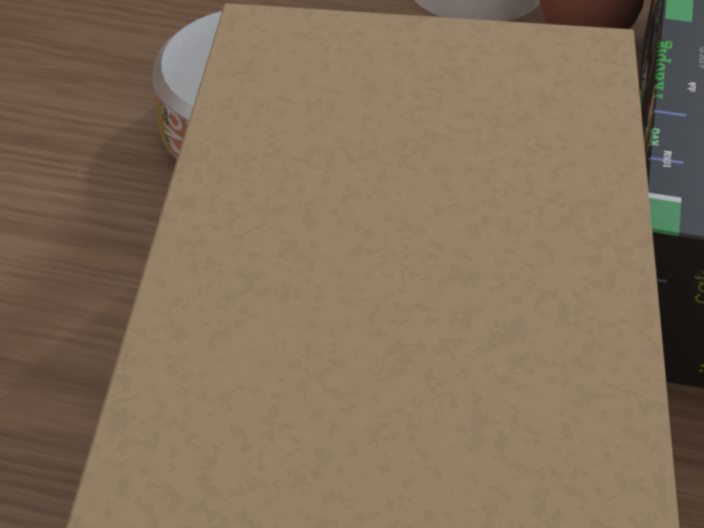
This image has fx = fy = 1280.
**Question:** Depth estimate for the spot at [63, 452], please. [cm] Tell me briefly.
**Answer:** About 43.3 cm.

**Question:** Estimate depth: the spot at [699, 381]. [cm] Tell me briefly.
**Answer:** About 45.1 cm from the camera.

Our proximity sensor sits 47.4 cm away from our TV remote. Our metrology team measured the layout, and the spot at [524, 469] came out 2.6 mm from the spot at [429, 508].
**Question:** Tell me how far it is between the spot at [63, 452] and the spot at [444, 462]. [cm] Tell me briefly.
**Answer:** Around 17 cm, point to point.

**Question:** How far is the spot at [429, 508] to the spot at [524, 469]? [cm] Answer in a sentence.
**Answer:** I think there's been a mix-up: it looks like 2.6 cm, not 2.6 mm.

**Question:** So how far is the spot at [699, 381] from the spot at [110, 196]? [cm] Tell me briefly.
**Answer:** 24.2 cm

